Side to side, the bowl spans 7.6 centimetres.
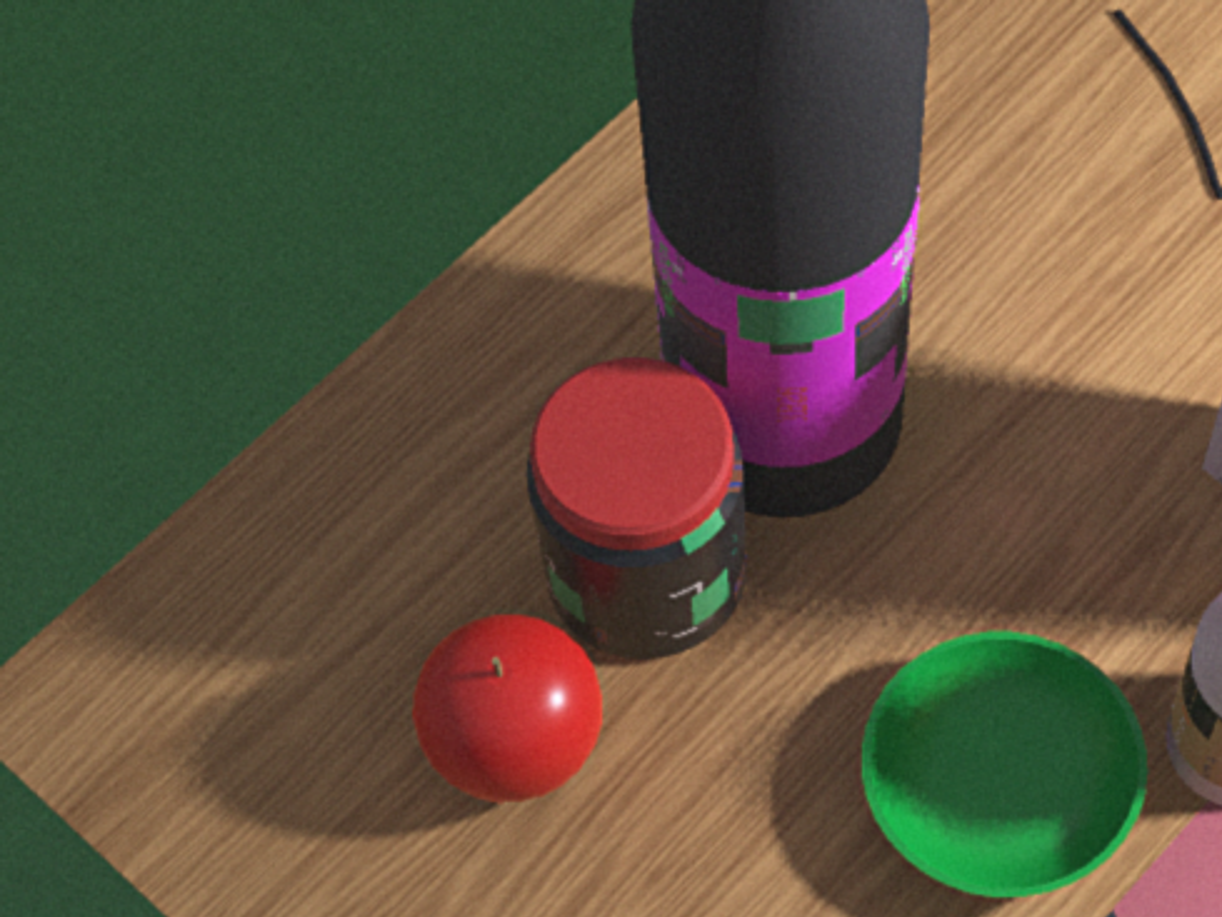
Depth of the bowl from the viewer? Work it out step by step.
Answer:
True span ≈ 7.6 cm, as given
Edge pixels: (863, 764), (1145, 764)
Span in the image = 1145 − 863 = 282 px
Focal length ≈ 2630 px
Depth = focal length × true span / span in the image = 2630 × 7.6 / 282 = 70.9 cm
